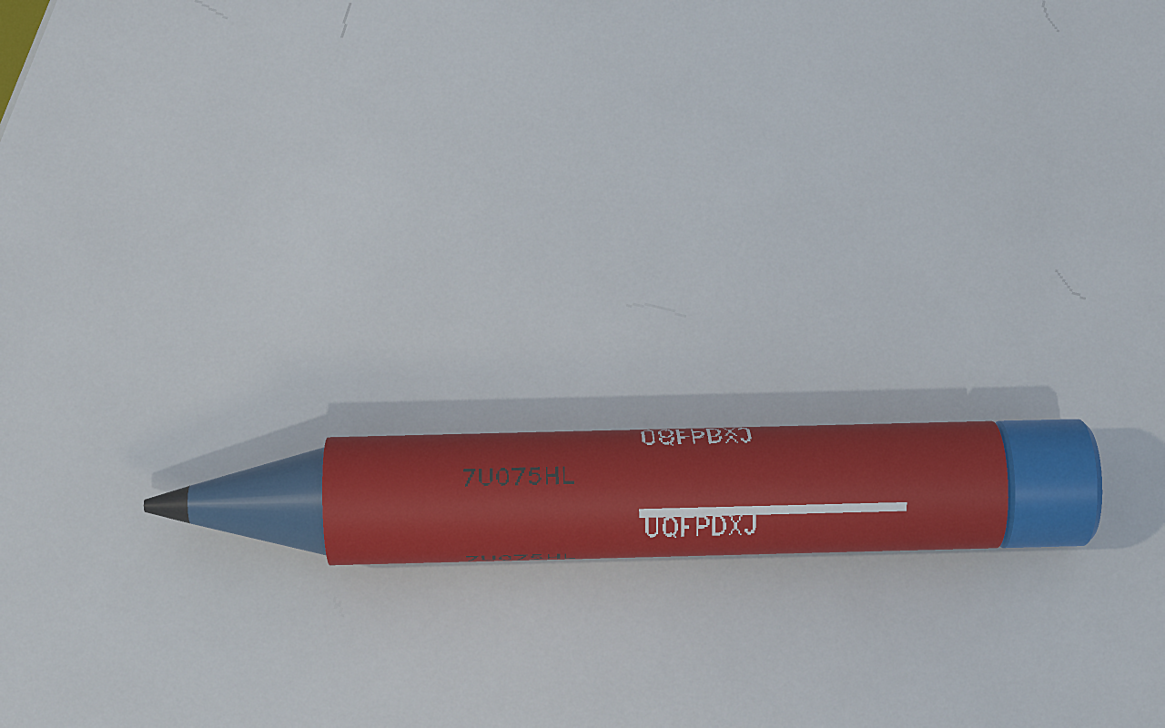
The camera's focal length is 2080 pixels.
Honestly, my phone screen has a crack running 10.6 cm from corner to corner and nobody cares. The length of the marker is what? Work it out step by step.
Depth ≈ 29.5 cm
Edge pixels: (144, 505), (1101, 482)
Span in pixels = √((1101 − 144)² + (505 − 482)²) = 957 px
Real span = depth × span in pixels / focal length = 29.5 × 957 / 2080 = 13.6 cm
